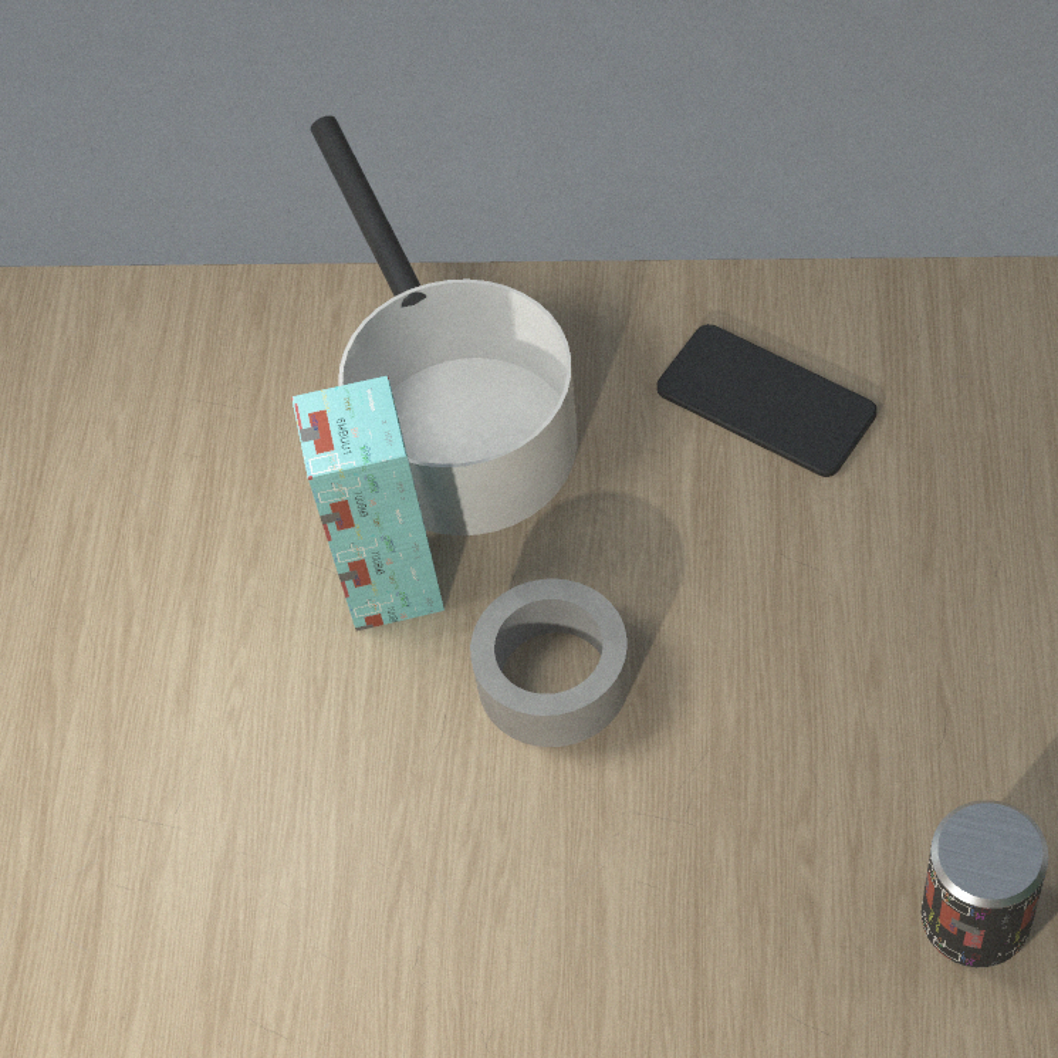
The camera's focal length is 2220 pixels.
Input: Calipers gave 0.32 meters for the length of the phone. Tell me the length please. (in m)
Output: 0.32 meters
